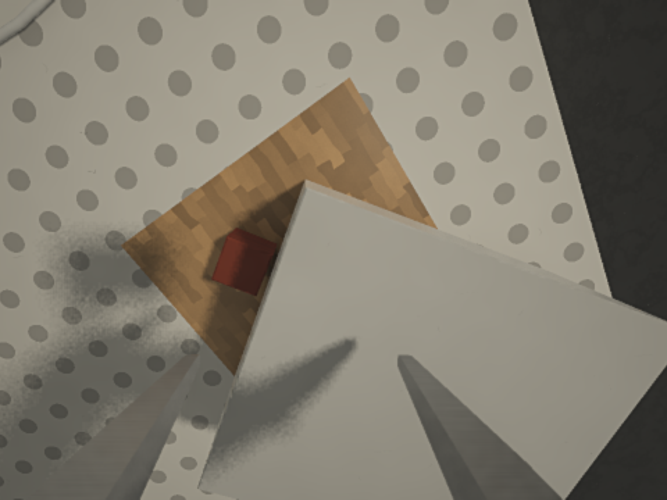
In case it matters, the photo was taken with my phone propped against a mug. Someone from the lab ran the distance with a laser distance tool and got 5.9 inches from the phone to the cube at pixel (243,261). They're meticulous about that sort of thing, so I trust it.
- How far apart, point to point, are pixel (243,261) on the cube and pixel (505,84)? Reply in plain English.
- In the real scene, pixel (243,261) on the cube and pixel (505,84) are separated by 6.3 inches, point to point.
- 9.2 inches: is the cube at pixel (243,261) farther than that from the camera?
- No
